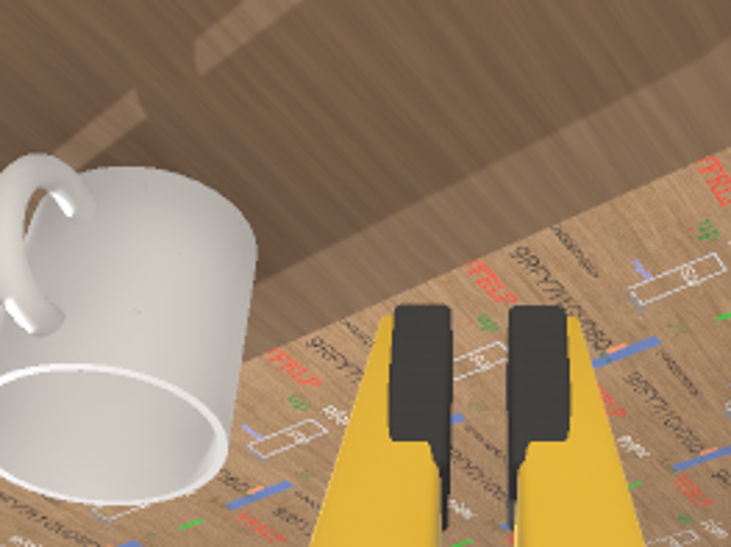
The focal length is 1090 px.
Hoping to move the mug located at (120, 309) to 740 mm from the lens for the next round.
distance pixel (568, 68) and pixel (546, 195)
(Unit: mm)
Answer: 56
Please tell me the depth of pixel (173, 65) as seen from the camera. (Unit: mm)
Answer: 335
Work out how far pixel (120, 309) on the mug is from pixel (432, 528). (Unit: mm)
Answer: 243
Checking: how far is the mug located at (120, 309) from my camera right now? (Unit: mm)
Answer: 329
